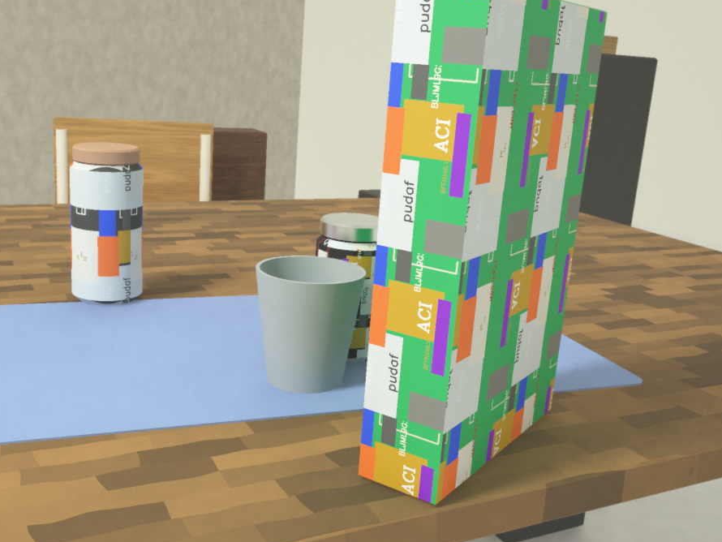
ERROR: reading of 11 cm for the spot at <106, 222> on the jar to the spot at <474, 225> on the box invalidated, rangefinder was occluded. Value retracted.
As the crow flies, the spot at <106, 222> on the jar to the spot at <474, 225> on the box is 45 cm.
